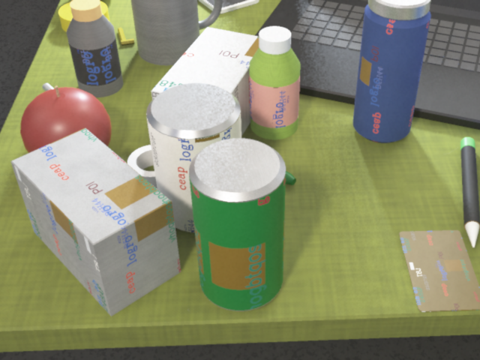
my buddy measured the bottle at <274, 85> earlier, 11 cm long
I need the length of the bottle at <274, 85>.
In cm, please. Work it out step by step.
Physical span = 11.0 cm, as given
So the length is 11.0 cm.
